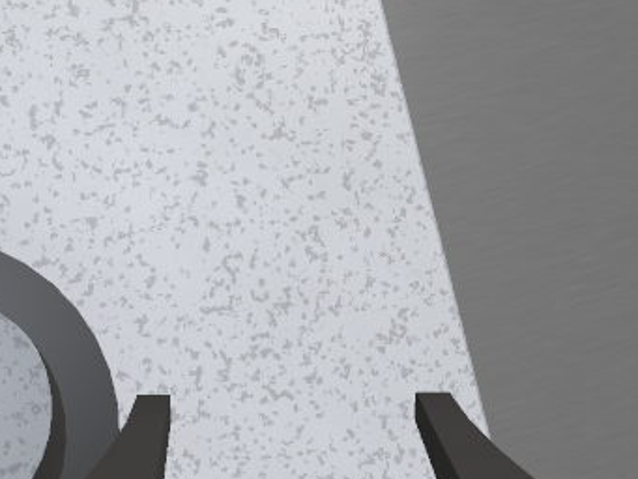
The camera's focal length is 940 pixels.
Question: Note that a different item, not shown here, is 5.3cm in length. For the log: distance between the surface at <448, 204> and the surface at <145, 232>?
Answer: ~85.3cm.

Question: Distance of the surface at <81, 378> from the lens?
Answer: ~23.8cm.

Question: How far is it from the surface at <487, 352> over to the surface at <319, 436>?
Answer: ~84.5cm.

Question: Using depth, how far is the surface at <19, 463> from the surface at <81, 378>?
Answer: ~5.8cm.

